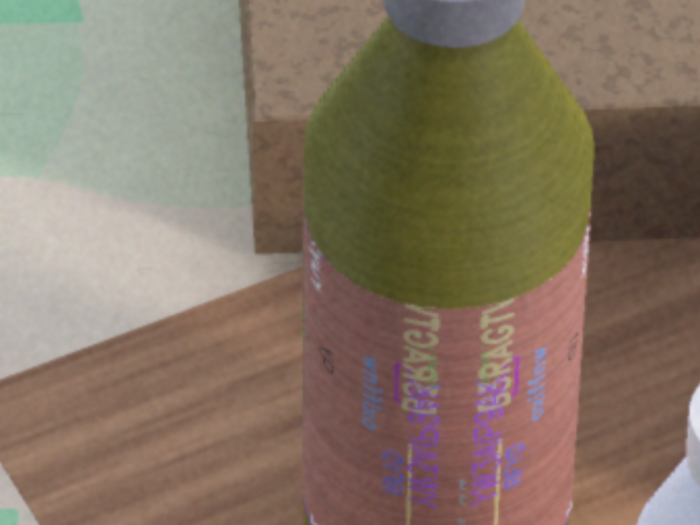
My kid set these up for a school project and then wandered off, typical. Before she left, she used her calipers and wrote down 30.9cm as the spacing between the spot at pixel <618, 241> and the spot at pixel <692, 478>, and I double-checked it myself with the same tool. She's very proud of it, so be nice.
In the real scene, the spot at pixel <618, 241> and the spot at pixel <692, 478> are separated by 30.9cm, point to point.
